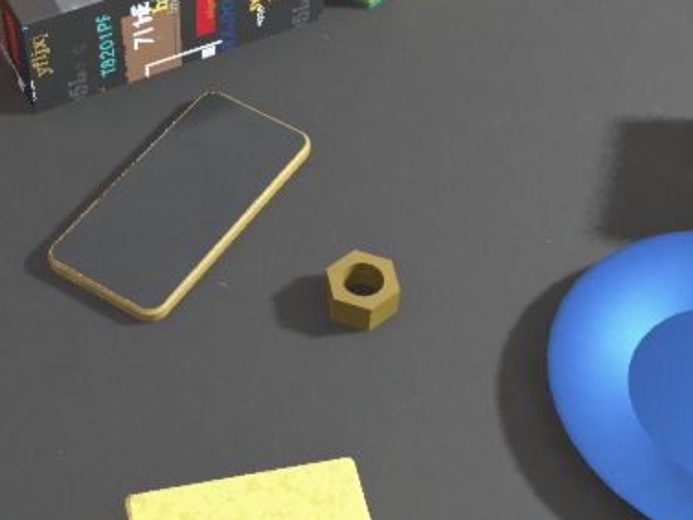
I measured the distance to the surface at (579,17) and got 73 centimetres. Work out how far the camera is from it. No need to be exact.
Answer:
73 centimetres
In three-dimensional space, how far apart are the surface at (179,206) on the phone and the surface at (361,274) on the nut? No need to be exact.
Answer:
~9 centimetres
